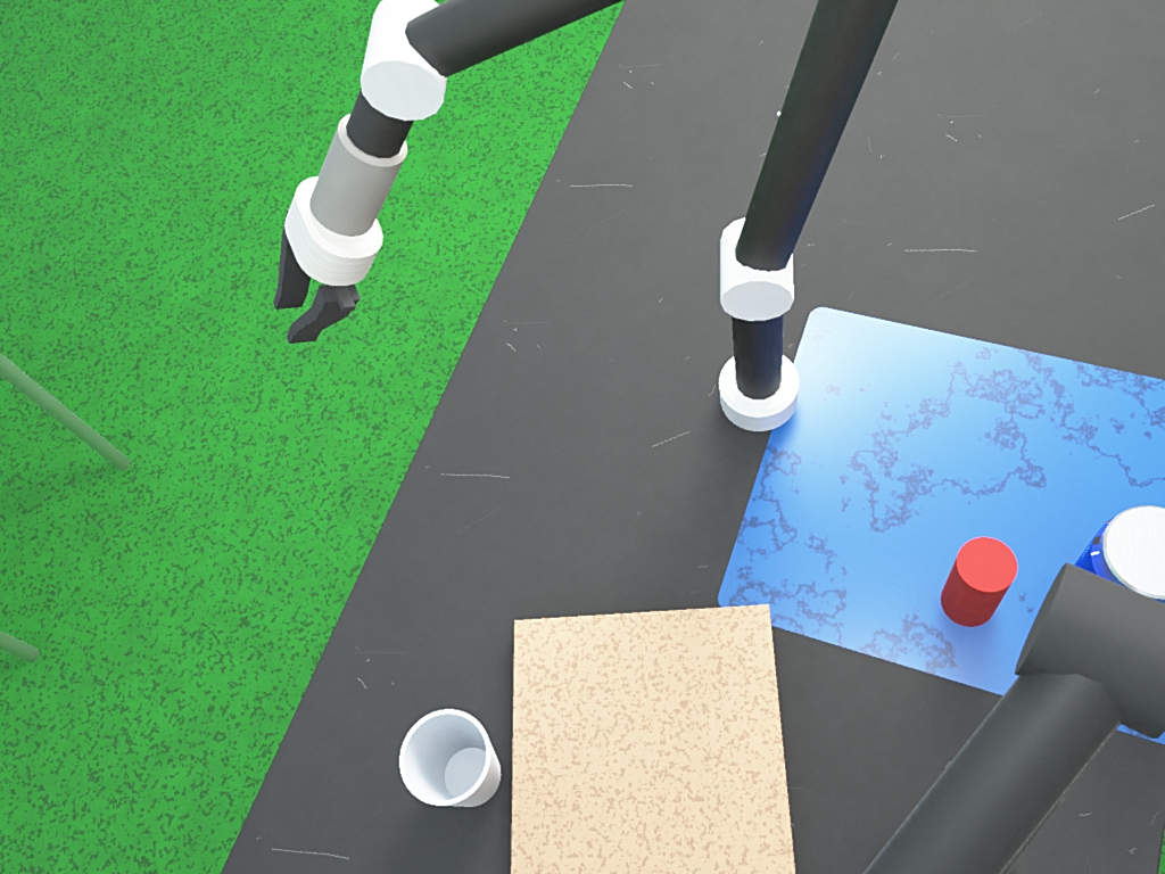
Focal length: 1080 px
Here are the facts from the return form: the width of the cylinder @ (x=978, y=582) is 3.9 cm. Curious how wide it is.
3.9 cm

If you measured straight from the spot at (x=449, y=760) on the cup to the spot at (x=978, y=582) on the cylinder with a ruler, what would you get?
42.7 cm

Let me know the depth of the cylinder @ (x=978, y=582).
77.7 cm

